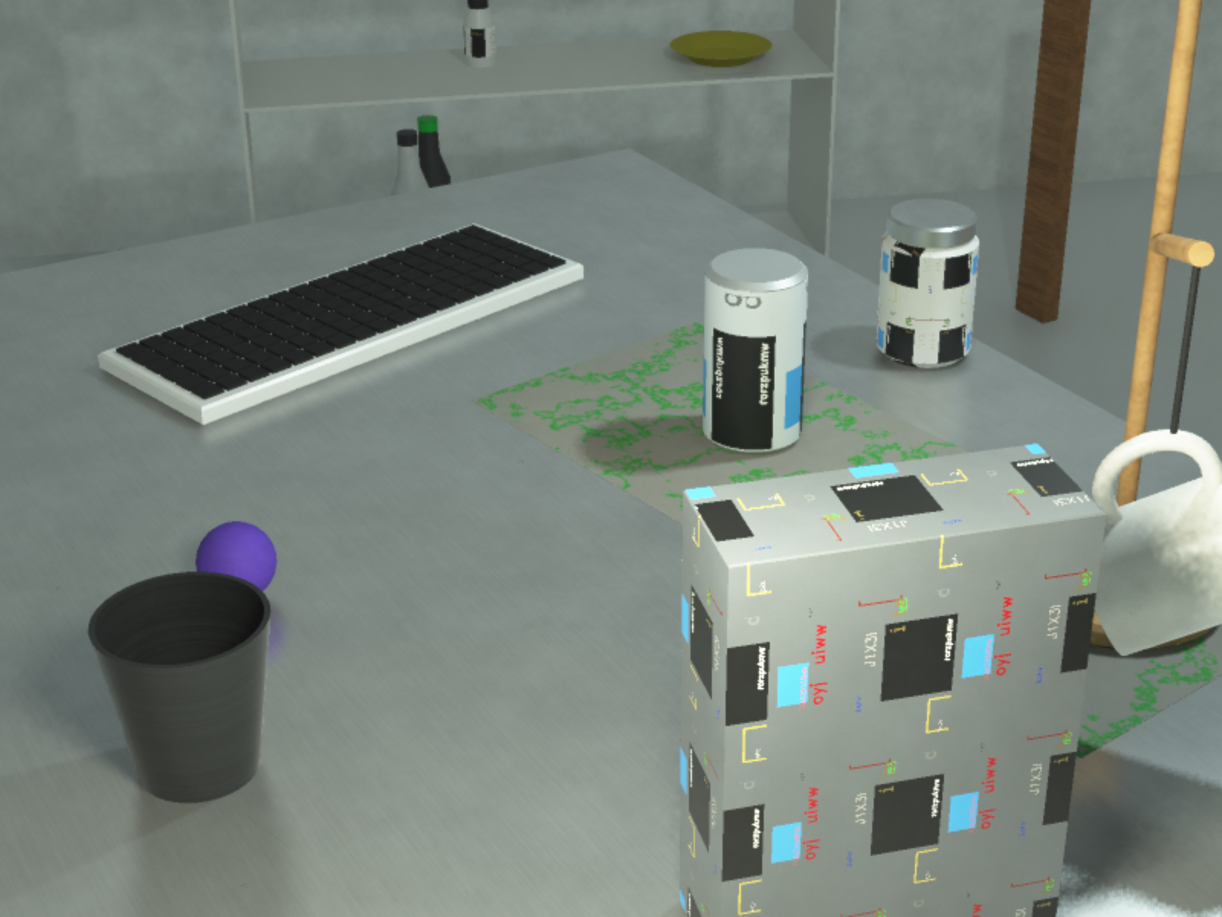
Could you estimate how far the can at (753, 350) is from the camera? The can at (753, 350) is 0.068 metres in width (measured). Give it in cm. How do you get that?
Actual size ≈ 6.8 cm (your figure)
Opposite edges: (705, 350), (804, 352)
Apparent size = √((804 - 705)² + (352 - 350)²) = 99 px
Focal length ≈ 1960 px
Depth = focal length · actual size / apparent size = 1960 · 6.8 / 99 = 134.6 cm
